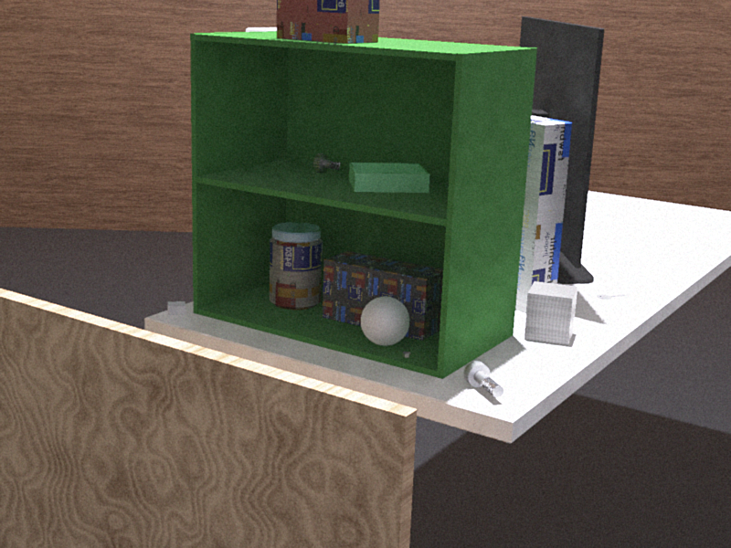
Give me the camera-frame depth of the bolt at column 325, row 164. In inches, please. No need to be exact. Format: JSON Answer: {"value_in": 59}
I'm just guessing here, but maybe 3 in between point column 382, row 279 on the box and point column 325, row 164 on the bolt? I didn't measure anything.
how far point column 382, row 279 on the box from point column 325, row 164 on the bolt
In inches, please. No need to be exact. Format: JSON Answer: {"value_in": 8}
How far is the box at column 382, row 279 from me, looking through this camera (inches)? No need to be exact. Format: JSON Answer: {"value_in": 55}
